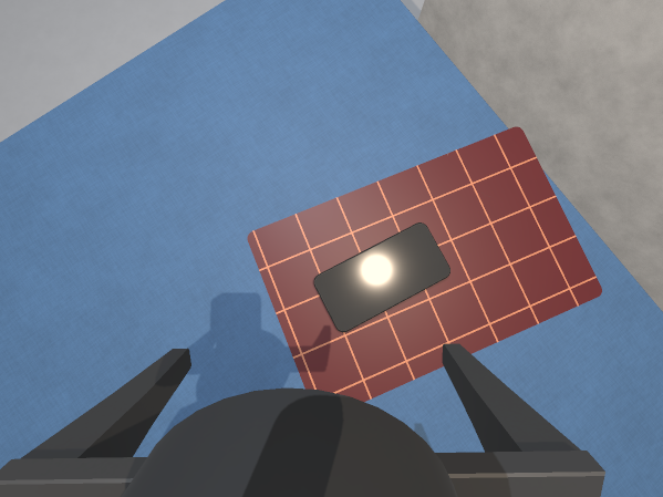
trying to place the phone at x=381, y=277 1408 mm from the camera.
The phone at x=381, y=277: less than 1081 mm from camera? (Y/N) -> Y
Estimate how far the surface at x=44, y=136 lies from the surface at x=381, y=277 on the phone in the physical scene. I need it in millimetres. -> about 438 mm
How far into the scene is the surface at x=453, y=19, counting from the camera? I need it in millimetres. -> about 706 mm
